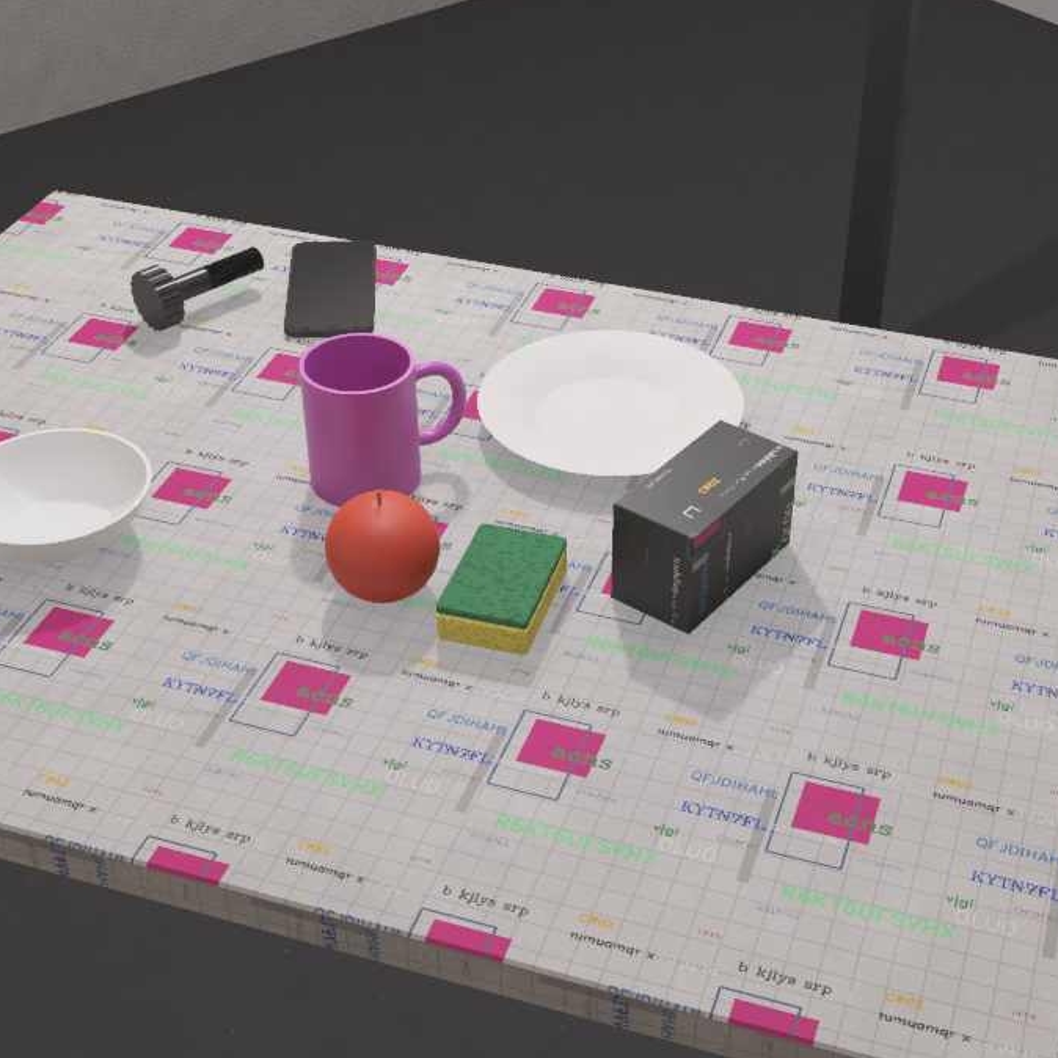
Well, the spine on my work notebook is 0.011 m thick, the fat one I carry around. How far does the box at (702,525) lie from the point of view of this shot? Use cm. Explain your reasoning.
Real size ≈ 14.5 cm
Endpoints: (616, 601), (786, 446)
Size in the image = √((786 - 616)² + (601 - 446)²) = 230 px
Focal length ≈ 1820 px
Distance from the camera = focal length × real size / size in the image = 1820 × 14.5 / 230 = 114.7 cm
